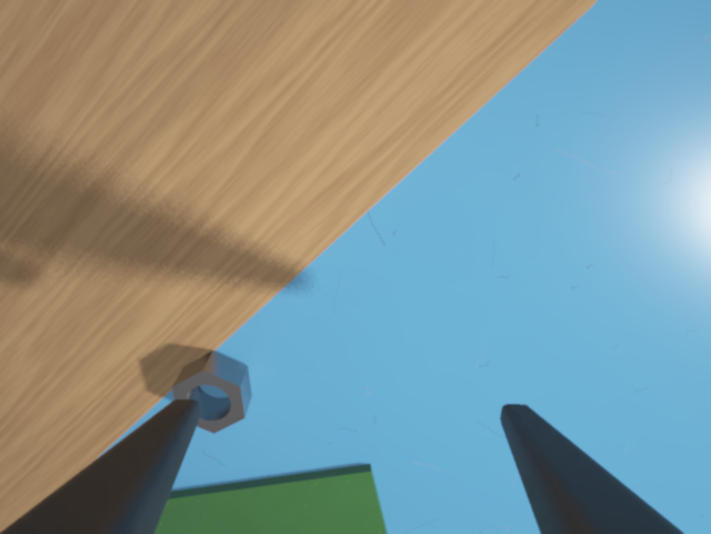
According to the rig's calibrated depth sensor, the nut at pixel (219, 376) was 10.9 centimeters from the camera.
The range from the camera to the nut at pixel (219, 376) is 10.9 centimeters.
